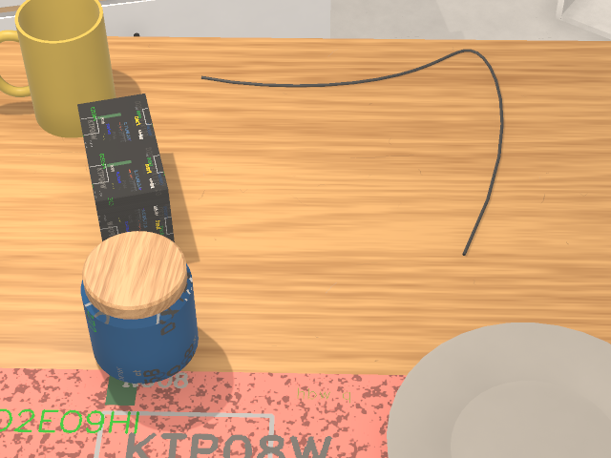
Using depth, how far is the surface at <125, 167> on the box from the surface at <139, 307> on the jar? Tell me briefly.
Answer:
17.1 centimetres or so.
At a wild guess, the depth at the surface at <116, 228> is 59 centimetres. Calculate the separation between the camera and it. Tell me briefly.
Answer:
Around 107.5 centimetres.
